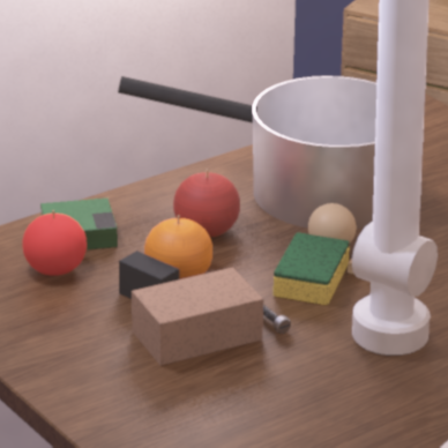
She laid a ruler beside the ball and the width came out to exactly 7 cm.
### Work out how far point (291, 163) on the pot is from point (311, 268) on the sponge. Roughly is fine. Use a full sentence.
The Euclidean distance from point (291, 163) on the pot to point (311, 268) on the sponge measures 23 cm.

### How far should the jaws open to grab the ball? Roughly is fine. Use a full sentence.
The width across the ball works out to 7 cm.

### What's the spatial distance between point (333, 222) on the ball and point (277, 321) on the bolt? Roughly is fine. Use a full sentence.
The vector from point (333, 222) on the ball to point (277, 321) on the bolt has a length of 25 cm.

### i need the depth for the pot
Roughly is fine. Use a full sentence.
In camera coordinates, the pot has a depth of 312 cm.

